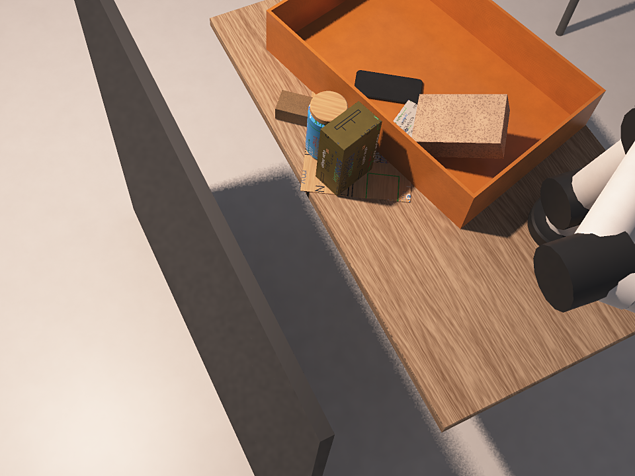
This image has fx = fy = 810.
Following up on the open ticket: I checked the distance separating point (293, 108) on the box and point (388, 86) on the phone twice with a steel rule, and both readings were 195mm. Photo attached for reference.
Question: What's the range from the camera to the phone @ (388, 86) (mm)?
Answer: Approx. 1518mm

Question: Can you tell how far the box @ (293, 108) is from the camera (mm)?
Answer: Approx. 1454mm

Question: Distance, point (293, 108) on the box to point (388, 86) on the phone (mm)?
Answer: 195mm

